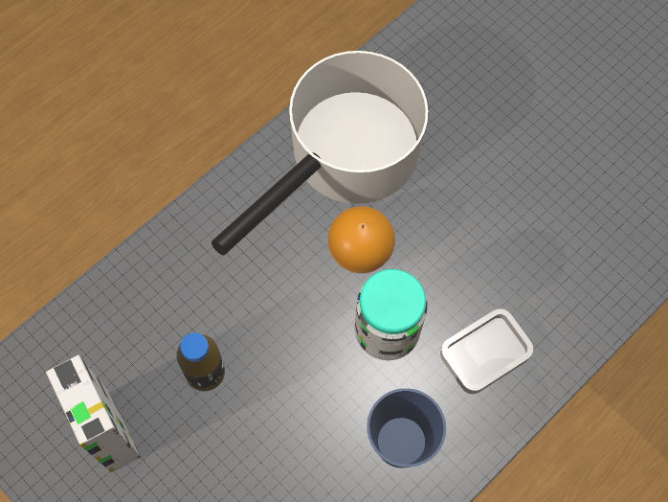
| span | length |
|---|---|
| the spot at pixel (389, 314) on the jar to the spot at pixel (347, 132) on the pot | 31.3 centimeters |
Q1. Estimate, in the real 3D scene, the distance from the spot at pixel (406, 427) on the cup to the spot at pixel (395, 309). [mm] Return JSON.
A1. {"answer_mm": 156}

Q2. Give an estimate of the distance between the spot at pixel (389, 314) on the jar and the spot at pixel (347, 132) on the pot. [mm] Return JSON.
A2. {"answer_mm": 313}

